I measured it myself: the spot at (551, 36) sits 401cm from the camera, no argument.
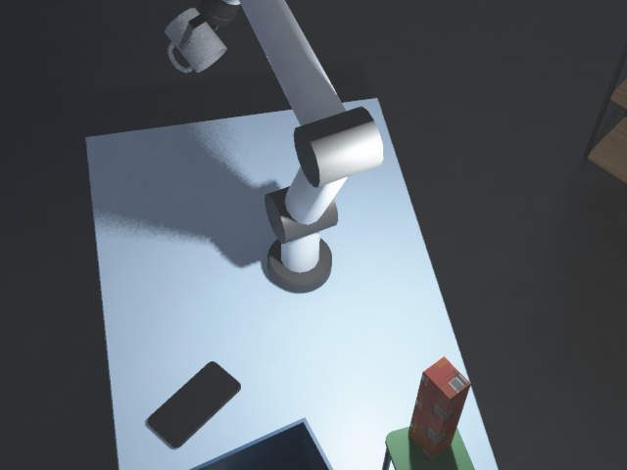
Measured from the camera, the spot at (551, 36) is 401cm away.
